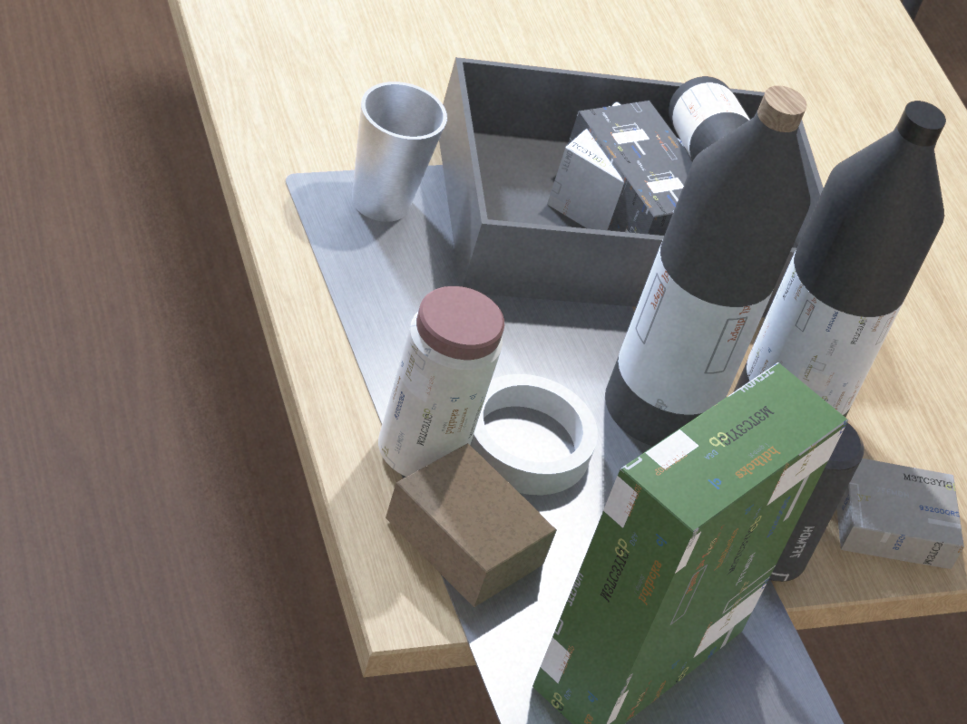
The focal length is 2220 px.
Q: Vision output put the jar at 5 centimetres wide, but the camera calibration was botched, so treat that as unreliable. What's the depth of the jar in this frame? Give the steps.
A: True size ~ 6.4 cm
Edges: (397, 370), (485, 396)
Apparent size = sqrt((485 - 397)**2 + (396 - 370)**2) = 92 px
Distance = focal length * true size / apparent size = 2220 * 6.4 / 92 = 154.4 cm
